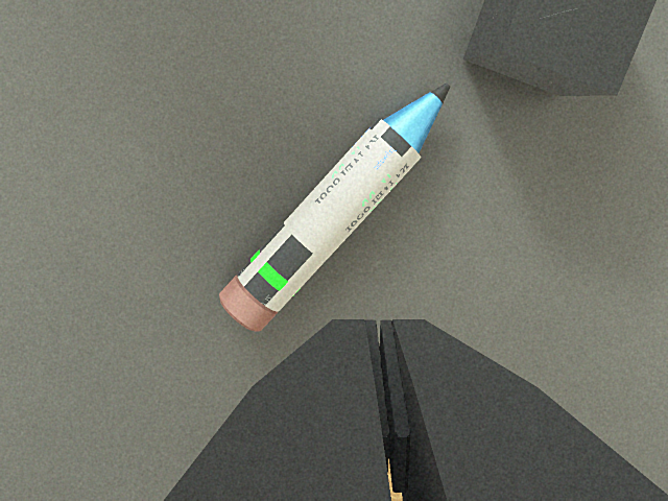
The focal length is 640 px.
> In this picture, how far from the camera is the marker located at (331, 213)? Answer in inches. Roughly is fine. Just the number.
7
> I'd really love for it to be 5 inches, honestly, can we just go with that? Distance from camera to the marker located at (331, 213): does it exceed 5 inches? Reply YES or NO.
YES
